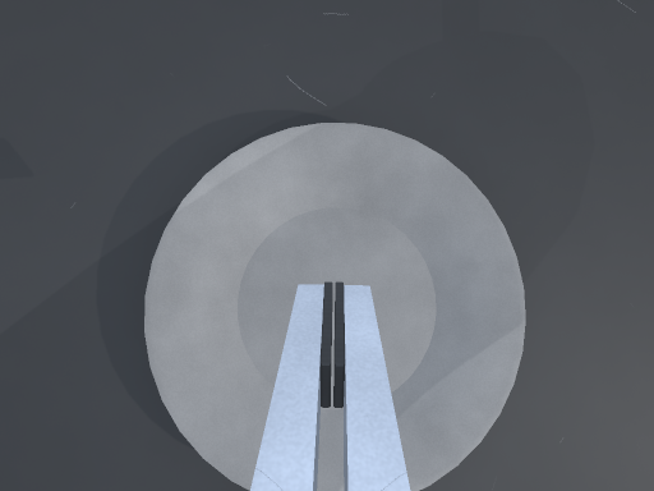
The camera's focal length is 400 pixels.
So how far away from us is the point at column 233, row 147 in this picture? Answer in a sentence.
The point at column 233, row 147 is at a depth of 211 mm.
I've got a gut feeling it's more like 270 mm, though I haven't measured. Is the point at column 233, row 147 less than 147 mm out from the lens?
no
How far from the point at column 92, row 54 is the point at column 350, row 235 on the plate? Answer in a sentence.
The direct distance between the point at column 350, row 235 on the plate and the point at column 92, row 54 works out to 166 mm.
